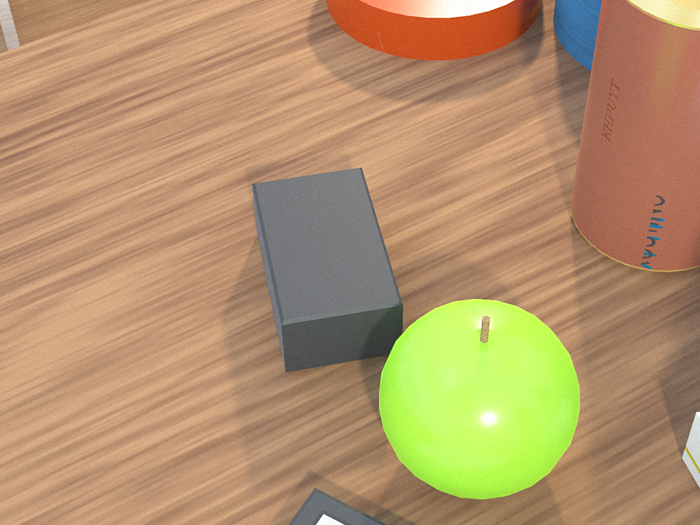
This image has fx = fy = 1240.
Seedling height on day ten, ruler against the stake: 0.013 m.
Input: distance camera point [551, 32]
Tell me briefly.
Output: The distance between the lens and point [551, 32] is 0.588 m.
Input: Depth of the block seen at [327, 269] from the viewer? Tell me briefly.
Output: Measured from the camera, the block seen at [327, 269] is 0.448 m away.
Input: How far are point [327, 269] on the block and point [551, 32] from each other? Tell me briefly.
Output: From point [327, 269] on the block to point [551, 32] it is 0.207 m.
